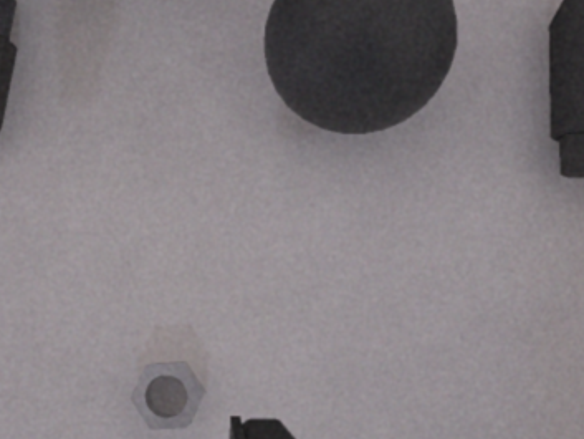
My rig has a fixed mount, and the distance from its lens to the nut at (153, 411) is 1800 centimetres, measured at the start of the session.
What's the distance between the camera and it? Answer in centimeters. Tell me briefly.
About 19.6 centimetres, going by the photo. Is 1800 centimetres a typo?
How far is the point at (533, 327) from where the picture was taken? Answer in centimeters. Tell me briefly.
20.7 centimetres from the camera.
